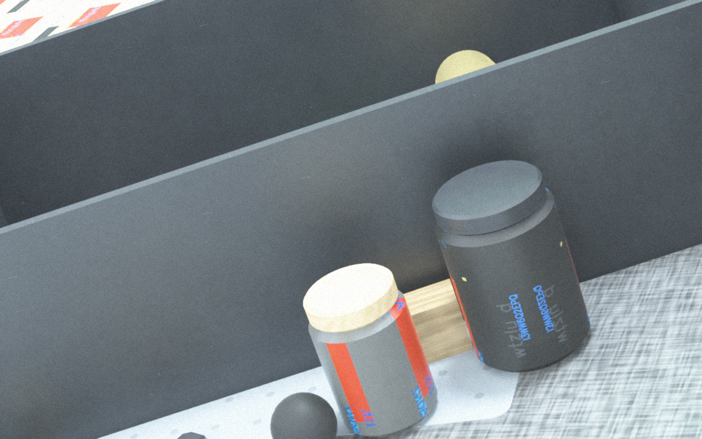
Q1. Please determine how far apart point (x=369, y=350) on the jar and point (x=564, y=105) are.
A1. 21.3 cm

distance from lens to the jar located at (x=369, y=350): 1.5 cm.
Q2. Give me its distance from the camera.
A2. It looks closer to 103.3 cm, so I'd double-check that 1.5 cm.

